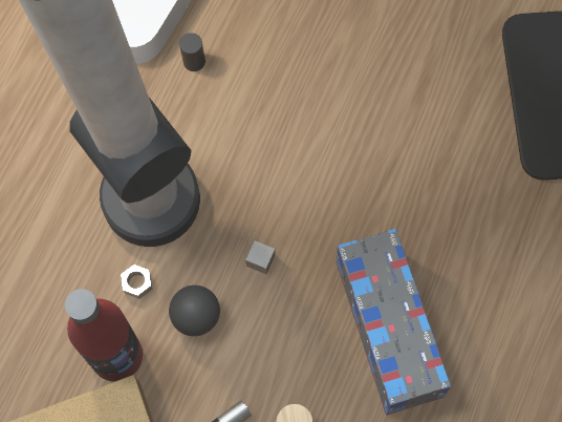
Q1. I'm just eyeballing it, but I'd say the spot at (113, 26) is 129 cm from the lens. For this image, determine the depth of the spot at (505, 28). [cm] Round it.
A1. 146

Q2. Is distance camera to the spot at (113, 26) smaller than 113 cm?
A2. Yes

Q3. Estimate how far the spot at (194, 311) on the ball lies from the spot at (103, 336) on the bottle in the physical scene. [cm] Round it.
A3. 15

